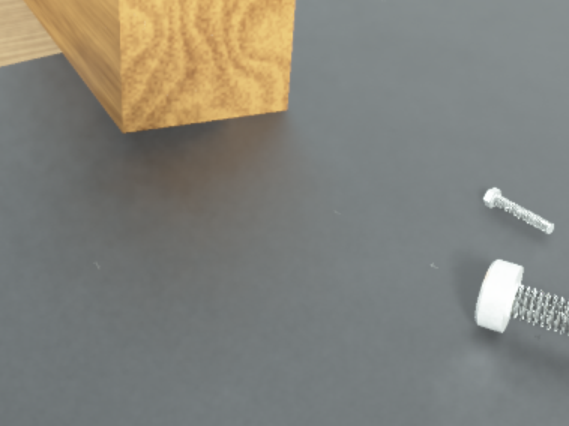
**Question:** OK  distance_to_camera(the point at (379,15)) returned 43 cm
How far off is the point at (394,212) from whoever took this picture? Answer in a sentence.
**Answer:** Measured from the camera, the point at (394,212) is 28.2 cm away.

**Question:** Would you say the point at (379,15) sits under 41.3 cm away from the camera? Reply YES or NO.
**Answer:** NO

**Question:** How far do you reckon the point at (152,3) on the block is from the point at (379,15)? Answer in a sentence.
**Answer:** As the crow flies, the point at (152,3) on the block to the point at (379,15) is 15.8 cm.

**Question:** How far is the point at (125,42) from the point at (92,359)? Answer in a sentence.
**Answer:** Between the point at (125,42) and the point at (92,359), the distance is 11.7 cm.

